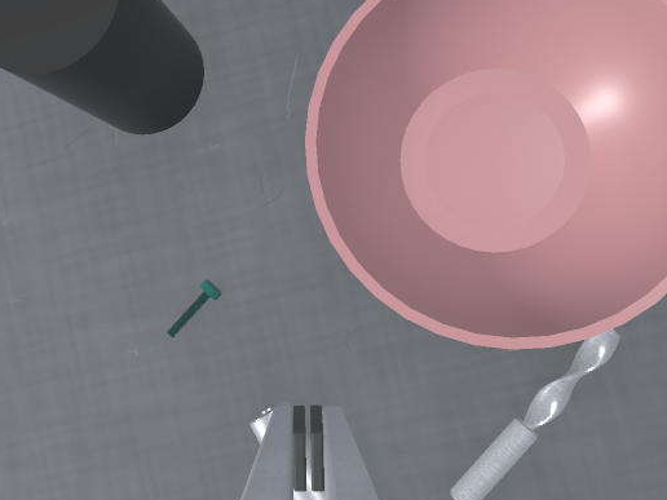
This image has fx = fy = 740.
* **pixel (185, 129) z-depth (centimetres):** 24.5
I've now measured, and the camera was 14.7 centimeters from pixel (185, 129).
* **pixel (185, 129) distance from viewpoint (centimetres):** 14.7
